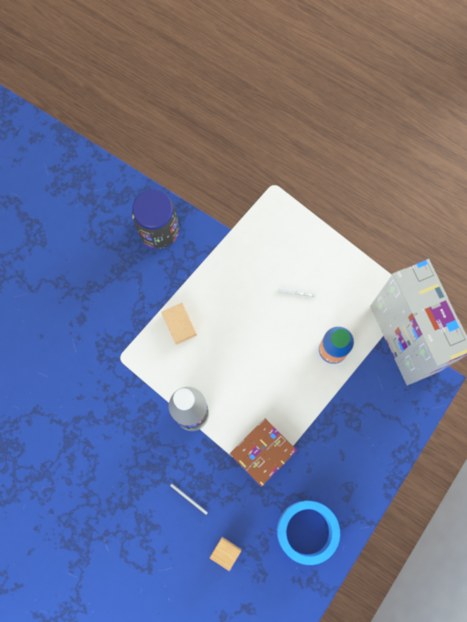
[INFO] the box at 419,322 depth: 120.3 cm.
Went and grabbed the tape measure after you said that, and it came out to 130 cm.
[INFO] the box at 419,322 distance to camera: 130 cm.
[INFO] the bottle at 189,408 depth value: 128.1 cm.
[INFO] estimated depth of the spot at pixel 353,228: 232.4 cm.
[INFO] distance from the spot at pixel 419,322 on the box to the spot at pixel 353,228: 105.8 cm.
